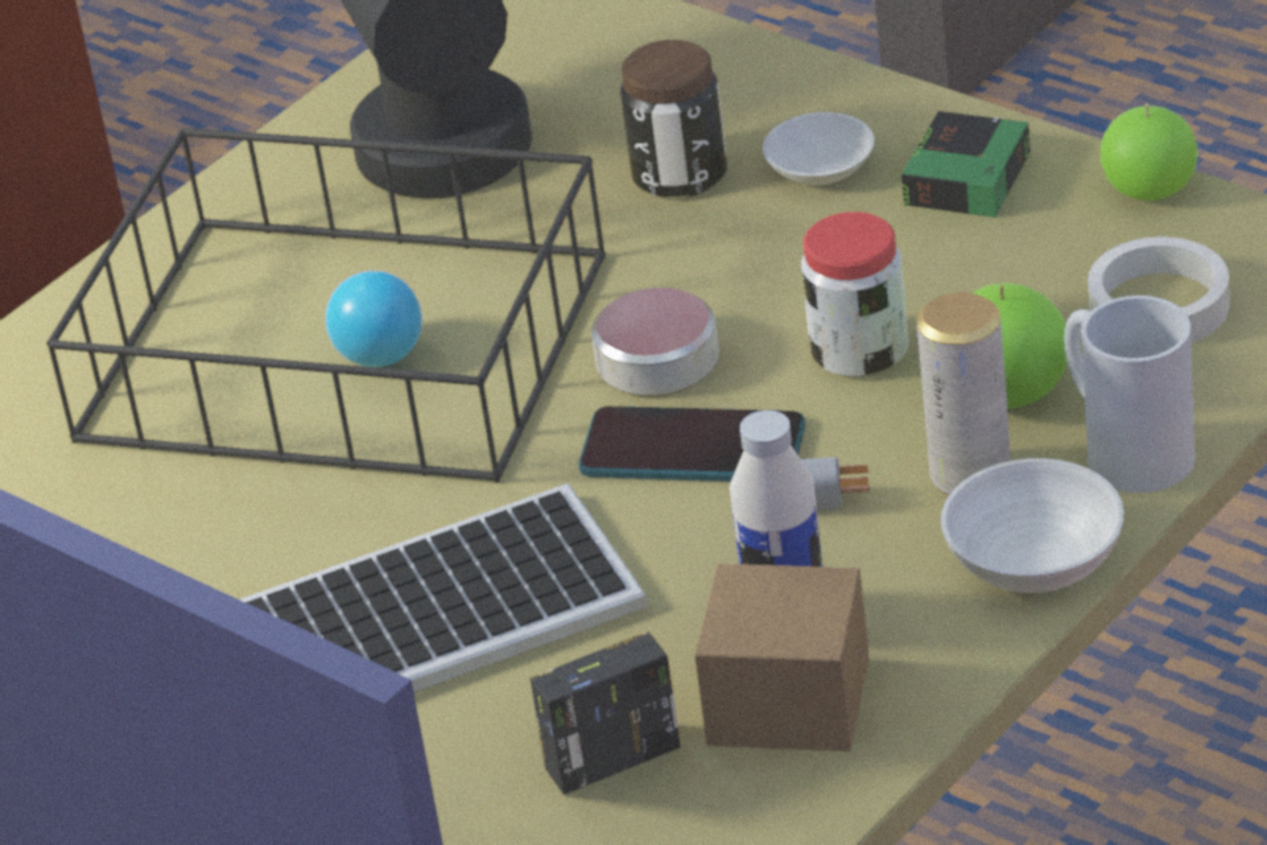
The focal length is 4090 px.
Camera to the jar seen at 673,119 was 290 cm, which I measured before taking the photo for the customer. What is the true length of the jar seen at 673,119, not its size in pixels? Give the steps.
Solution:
Distance from the camera: about 290.0 cm (as stated)
Endpoints: (662, 41), (683, 197)
Size in pixels = sqrt((683 - 662)^2 + (197 - 41)^2) = 157 px
True size = distance from the camera * size in pixels / focal length = 290.0 * 157 / 4090 = 11.1 cm
